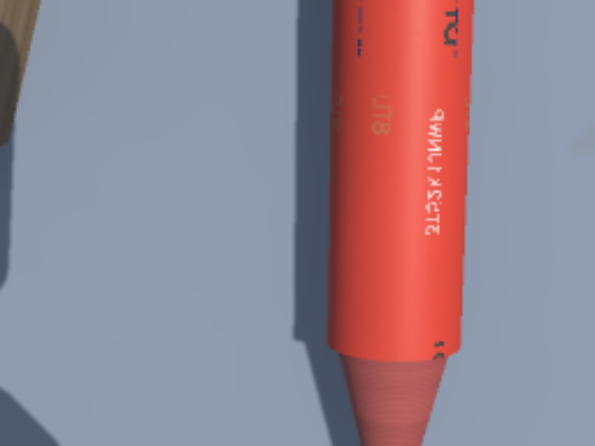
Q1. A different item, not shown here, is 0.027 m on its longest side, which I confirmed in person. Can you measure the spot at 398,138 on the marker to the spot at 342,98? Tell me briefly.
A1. About 0.007 m apart.

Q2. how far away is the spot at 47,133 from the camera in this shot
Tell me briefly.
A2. 0.135 m, roughly.

